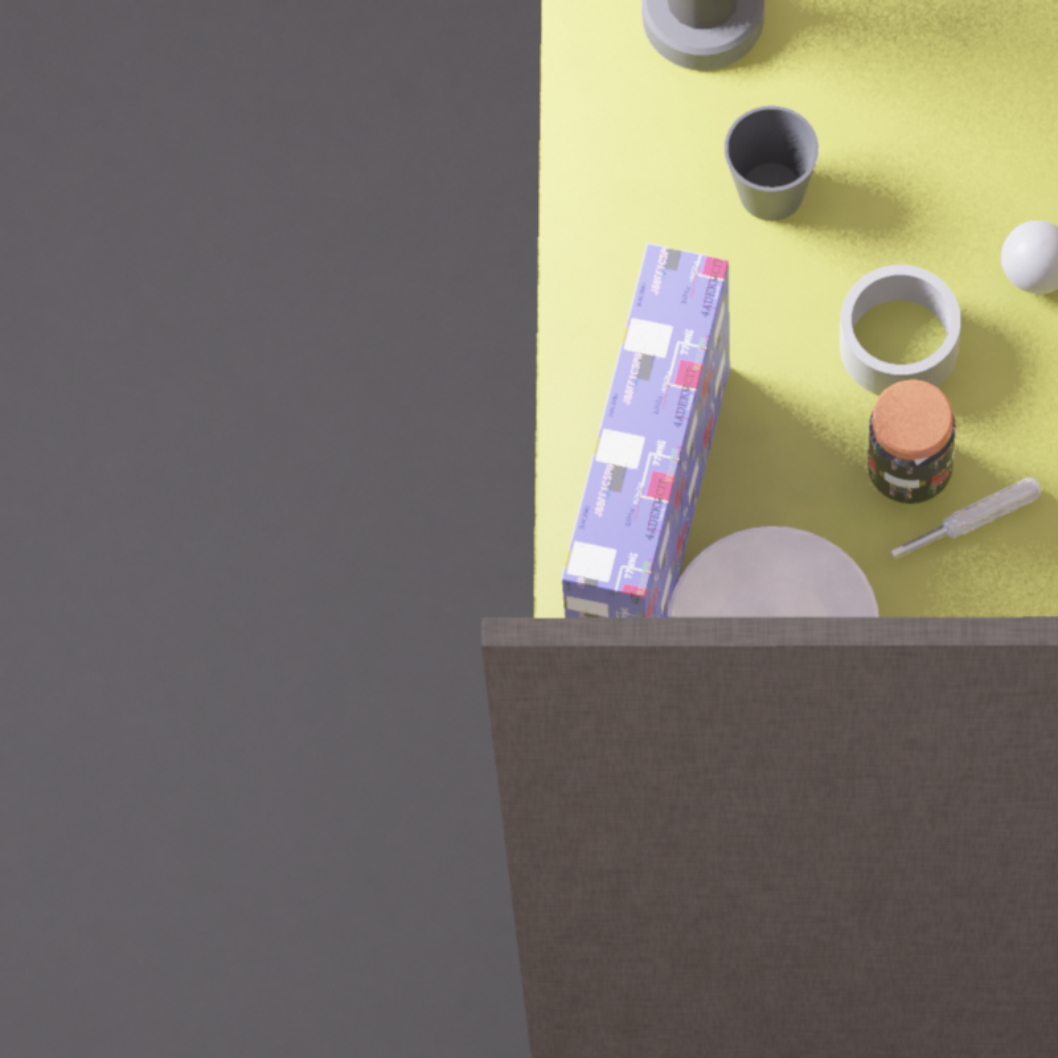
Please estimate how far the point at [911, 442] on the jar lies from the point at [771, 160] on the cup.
0.31 m

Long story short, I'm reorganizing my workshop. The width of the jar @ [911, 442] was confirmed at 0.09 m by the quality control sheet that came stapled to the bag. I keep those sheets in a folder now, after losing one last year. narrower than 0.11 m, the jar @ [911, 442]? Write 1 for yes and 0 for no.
1

